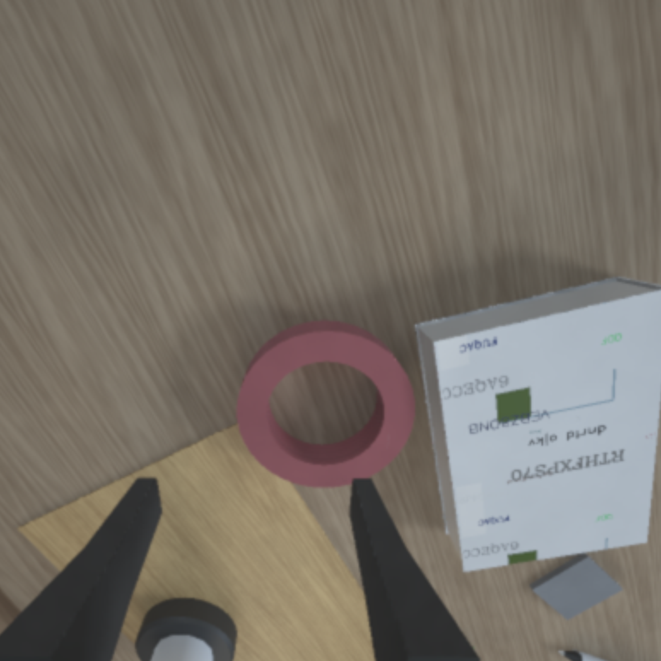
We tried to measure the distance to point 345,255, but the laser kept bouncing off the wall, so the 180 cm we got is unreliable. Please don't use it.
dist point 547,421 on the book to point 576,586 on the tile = 20.1 cm
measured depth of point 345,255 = 23.5 cm
